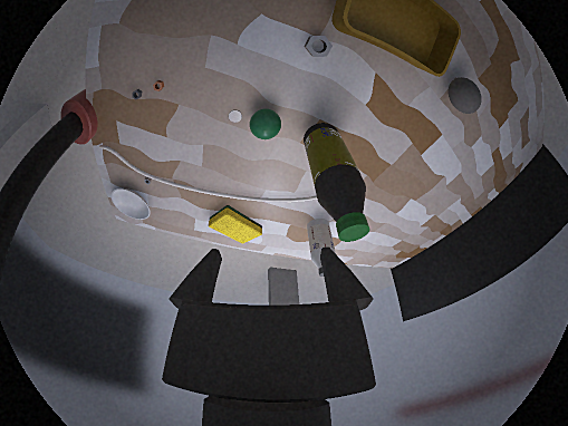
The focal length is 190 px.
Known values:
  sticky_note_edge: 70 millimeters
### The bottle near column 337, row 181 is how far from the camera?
about 171 millimeters

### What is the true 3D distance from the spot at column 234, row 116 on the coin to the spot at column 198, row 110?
about 52 millimeters

